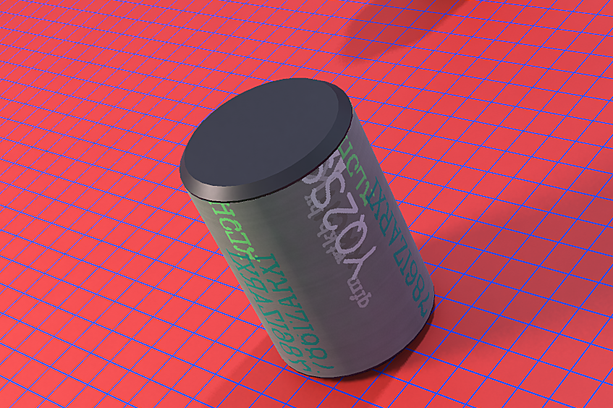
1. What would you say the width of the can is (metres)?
0.071
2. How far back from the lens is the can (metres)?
0.544
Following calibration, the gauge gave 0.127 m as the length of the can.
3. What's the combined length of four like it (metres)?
0.508
